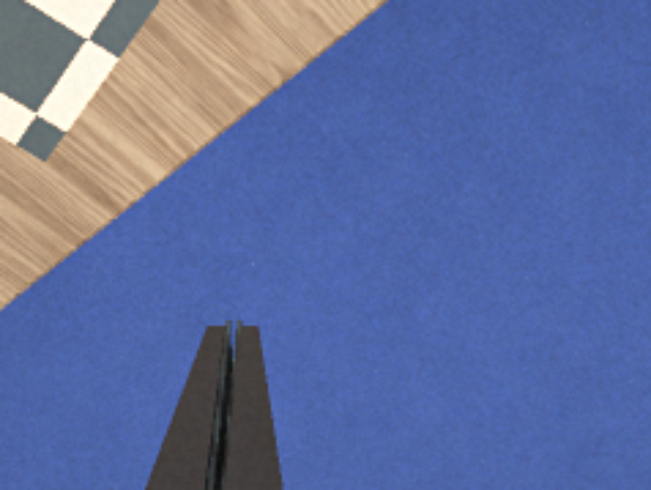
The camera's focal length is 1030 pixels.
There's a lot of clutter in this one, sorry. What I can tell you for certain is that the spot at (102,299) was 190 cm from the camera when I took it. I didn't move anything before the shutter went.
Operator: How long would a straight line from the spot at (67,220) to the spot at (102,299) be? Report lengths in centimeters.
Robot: 142.5 cm.
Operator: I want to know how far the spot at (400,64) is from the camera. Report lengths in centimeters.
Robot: 161.2 cm.
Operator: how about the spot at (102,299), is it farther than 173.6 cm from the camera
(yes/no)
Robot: Yes.
